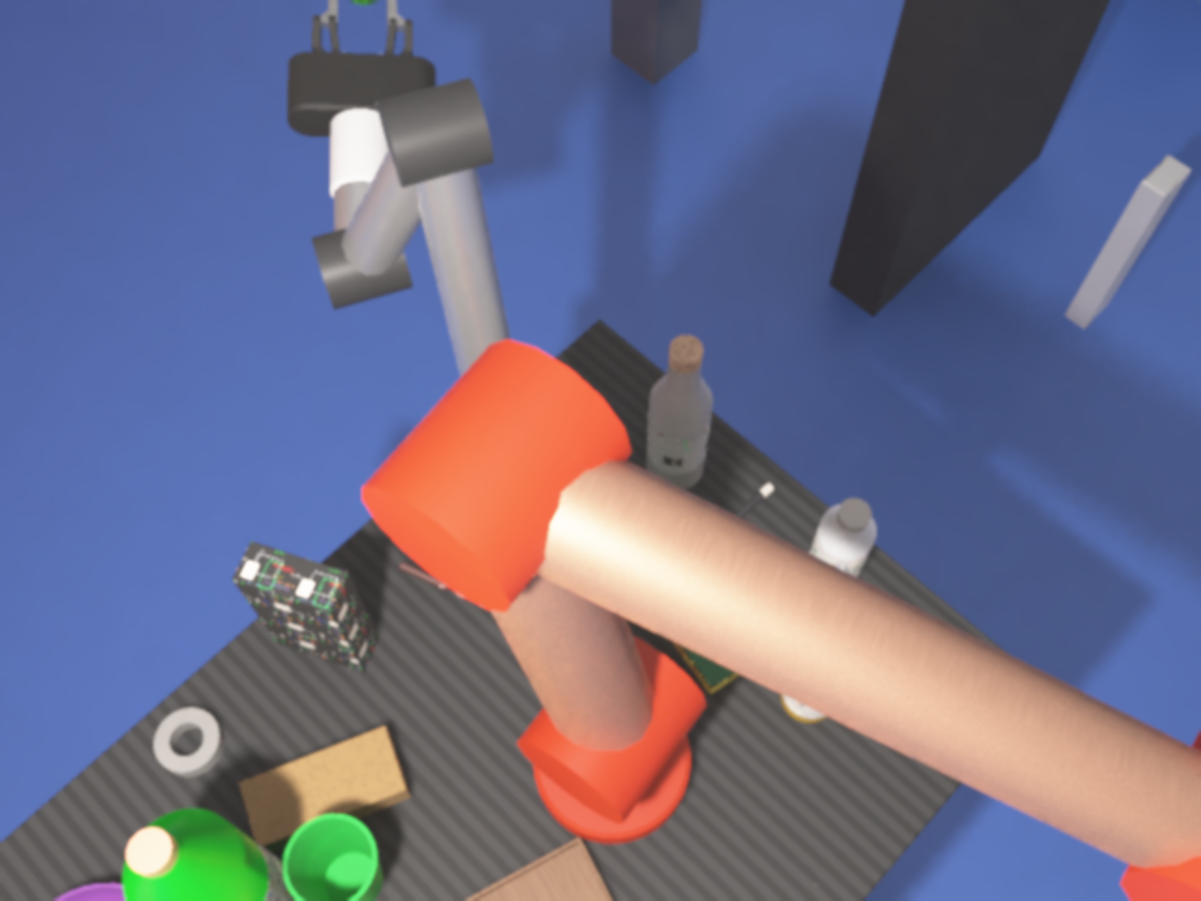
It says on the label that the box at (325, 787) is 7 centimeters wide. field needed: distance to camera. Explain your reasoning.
Physical span = 7.0 cm, as given
Edge pixels: (310, 756), (333, 814)
Span in pixels = sqrt((333 - 310)^2 + (814 - 756)^2) = 62 px
Focal length: about 1290 px
Distance from the camera = focal length * physical span / span in pixels = 1290 * 7.0 / 62 = 145.6 cm
